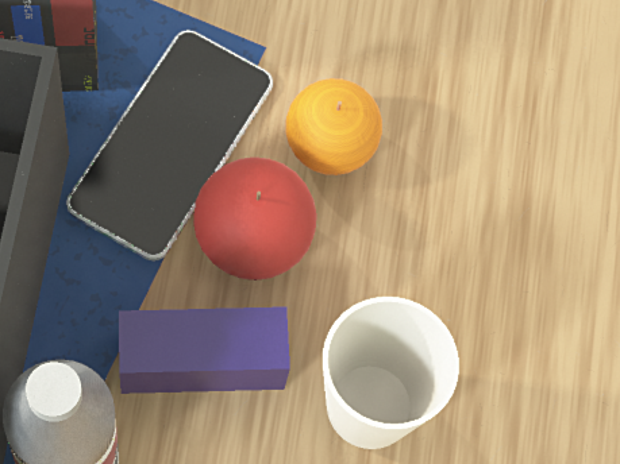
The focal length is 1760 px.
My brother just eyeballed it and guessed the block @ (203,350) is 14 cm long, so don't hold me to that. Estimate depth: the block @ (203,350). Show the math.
True size ≈ 10.6 cm
Edges: (119, 352), (287, 348)
Size in the image = √((287 − 119)² + (352 − 348)²) = 168 px
Depth = focal length × true size ÷ size in the image = 1760 × 10.6 ÷ 168 = 111.0 cm
